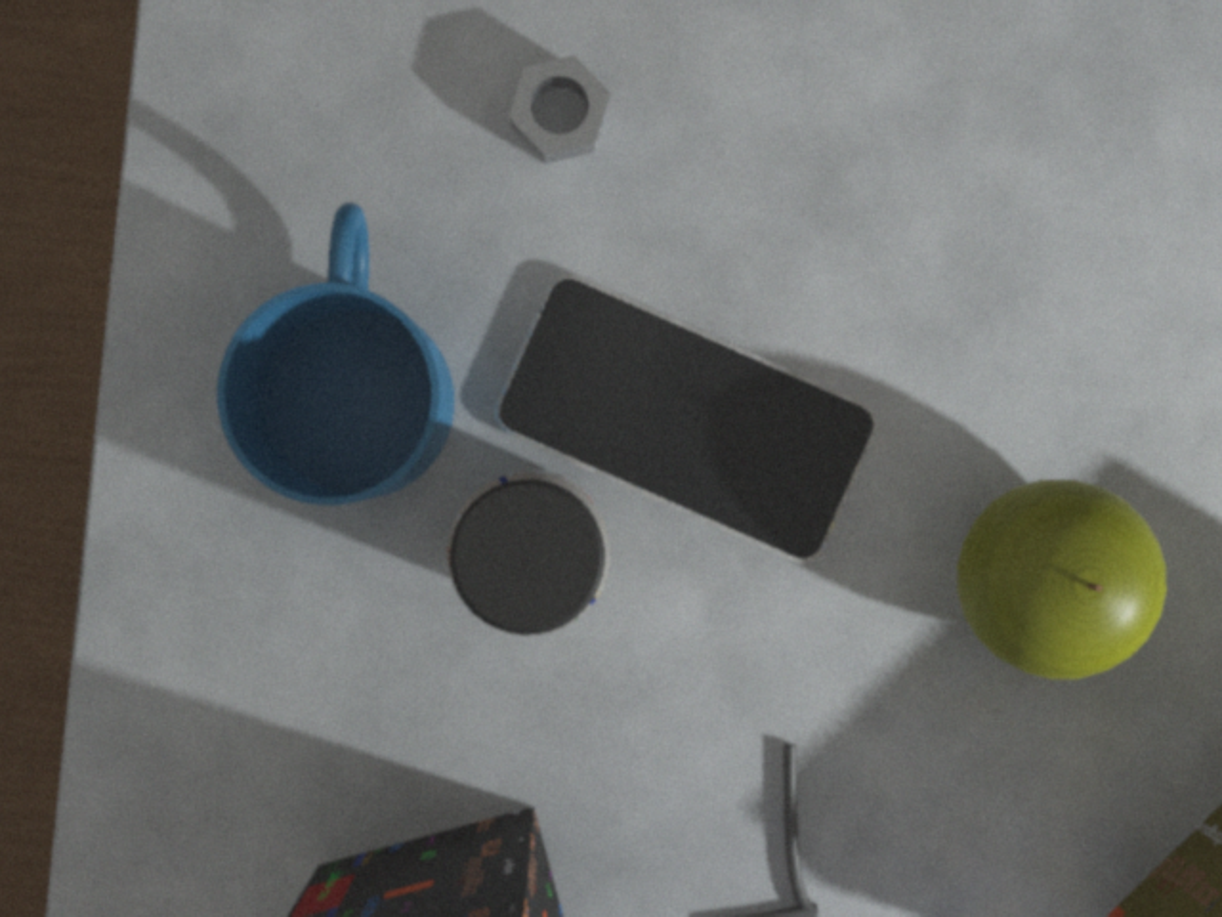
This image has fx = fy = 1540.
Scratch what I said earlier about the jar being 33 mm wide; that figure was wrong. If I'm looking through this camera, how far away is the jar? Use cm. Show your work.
Actual size ≈ 5.7 cm
Edges: (449, 573), (606, 534)
Size in the image = sqrt((606 - 449)^2 + (573 - 534)^2) = 162 px
Depth = focal length * actual size / size in the image = 1540 * 5.7 / 162 = 54.2 cm
